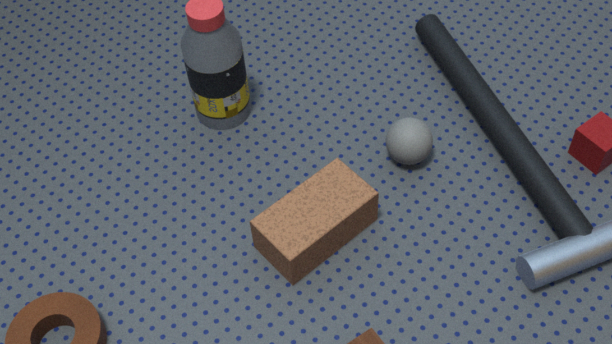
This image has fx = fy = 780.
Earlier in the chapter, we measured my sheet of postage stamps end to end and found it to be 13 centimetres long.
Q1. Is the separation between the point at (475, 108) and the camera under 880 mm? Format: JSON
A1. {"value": true}

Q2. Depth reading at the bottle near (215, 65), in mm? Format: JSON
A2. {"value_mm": 636}

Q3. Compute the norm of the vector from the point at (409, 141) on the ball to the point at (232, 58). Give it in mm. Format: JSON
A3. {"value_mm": 160}

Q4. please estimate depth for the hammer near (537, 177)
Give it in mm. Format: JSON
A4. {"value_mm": 624}

